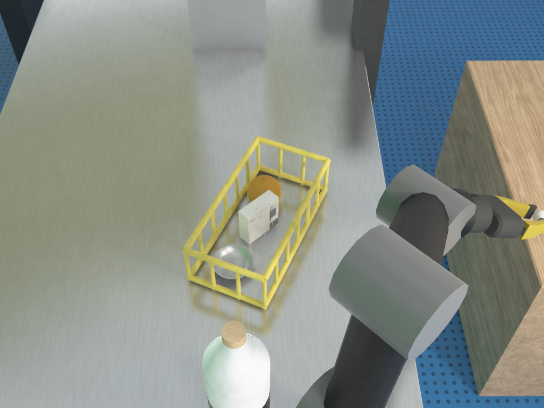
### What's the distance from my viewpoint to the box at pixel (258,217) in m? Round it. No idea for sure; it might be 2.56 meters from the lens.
1.22 meters

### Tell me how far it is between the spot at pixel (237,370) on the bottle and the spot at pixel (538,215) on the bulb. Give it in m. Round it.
0.66 meters

